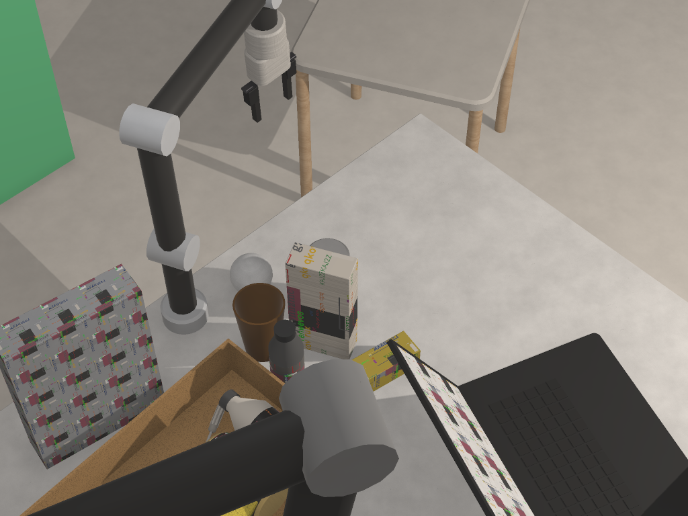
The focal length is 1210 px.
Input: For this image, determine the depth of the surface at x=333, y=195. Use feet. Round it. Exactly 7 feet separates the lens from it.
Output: 7 feet
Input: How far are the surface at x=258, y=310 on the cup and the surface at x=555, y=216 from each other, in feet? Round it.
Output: 2 feet
